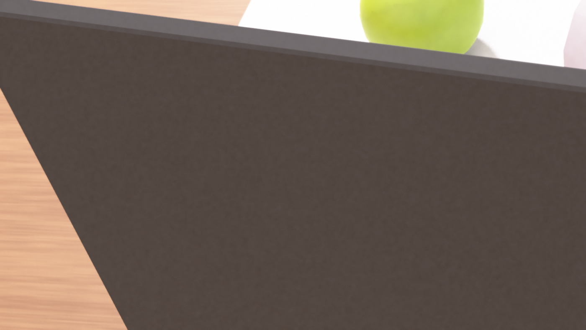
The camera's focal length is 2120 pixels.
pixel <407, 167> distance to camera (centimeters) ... 60.3
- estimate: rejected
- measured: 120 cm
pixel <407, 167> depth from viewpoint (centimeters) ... 120
